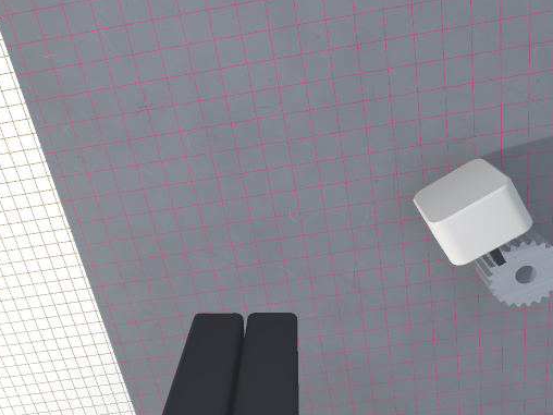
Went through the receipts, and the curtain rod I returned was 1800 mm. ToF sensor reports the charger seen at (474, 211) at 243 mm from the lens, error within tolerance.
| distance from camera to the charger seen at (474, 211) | 243 mm. |
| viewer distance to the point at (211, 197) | 296 mm. |
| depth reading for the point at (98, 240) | 308 mm. |
